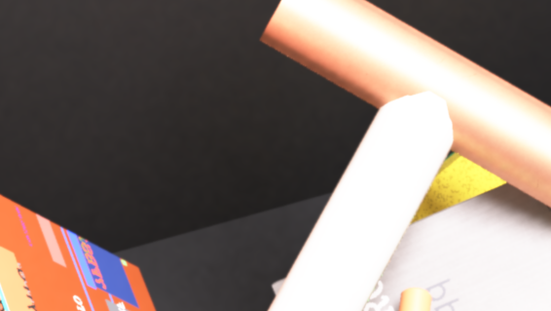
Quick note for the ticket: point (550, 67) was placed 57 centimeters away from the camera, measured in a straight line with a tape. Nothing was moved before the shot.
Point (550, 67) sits 57 centimeters from the camera.
